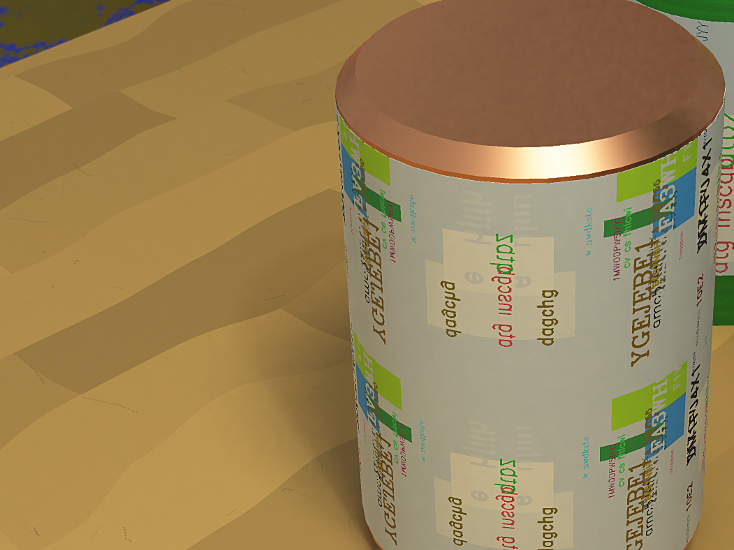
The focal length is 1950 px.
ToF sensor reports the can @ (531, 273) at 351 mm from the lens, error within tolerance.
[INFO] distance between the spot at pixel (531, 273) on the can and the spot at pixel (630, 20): 62 mm
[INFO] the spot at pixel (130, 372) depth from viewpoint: 479 mm
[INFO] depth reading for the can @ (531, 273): 351 mm
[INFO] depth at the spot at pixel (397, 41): 379 mm
